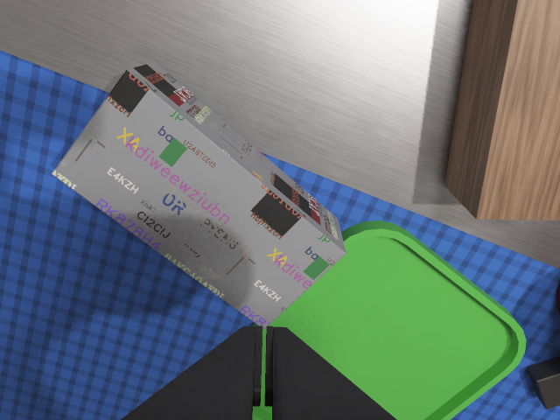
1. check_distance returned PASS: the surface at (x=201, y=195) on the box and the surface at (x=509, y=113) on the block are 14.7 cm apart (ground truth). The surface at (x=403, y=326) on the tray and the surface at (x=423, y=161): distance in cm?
11.5
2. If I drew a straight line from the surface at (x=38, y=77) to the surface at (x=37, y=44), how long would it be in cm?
1.8
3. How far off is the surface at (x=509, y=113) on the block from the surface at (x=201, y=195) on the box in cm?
14.7
